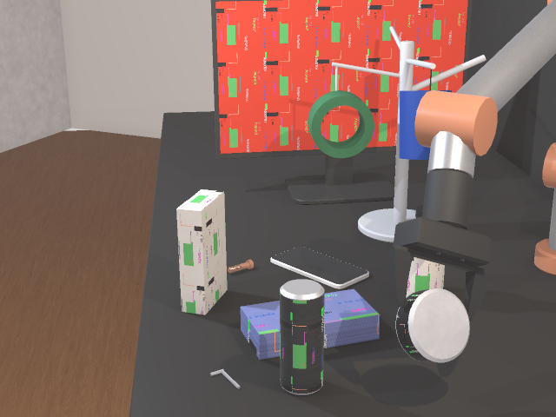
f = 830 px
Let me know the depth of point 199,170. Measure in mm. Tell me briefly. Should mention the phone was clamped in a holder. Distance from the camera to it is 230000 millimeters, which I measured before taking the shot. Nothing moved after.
About 1902 millimeters, going by the photo. Is 230000 millimeters a typo?
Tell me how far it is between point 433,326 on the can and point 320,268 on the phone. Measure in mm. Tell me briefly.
roughly 418 millimeters
